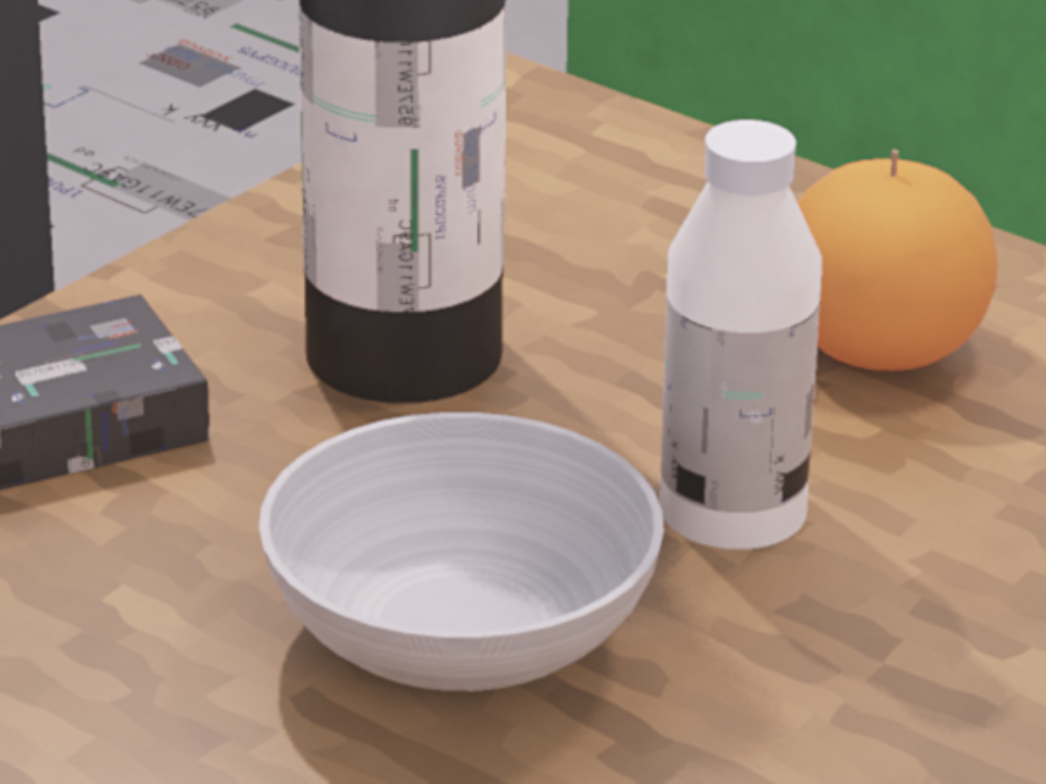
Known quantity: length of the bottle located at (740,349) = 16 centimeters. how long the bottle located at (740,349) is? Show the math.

Physical size ≈ 16.0 cm (from the question)
No estimate is needed, so the answer is 16.0 cm.
